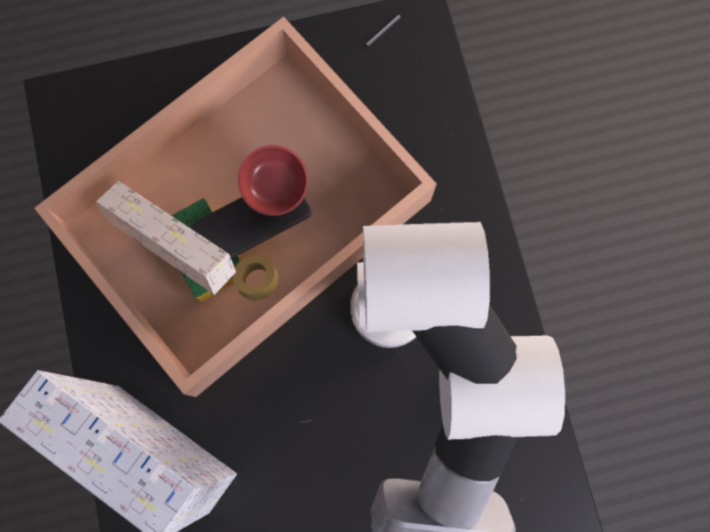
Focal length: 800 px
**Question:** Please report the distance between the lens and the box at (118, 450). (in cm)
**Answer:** 73.6

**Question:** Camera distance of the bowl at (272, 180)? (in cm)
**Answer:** 100.8

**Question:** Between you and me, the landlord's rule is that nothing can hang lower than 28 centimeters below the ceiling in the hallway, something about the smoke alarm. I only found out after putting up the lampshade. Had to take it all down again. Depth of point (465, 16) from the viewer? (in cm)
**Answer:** 214.7

